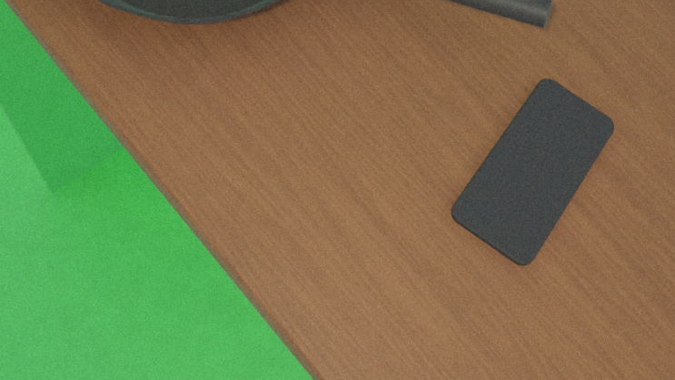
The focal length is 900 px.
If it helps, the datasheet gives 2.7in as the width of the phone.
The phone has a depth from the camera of 26.6in.
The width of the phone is 2.7in.
